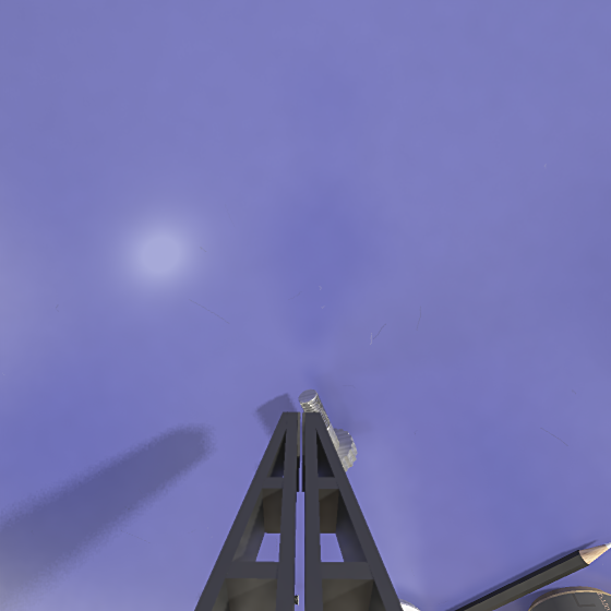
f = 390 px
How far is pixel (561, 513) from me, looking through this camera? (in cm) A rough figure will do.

19 cm.

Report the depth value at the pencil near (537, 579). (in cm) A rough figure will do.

21 cm.

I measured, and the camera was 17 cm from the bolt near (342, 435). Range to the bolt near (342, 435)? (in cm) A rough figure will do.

17 cm.

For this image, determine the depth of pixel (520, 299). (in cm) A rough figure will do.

14 cm.

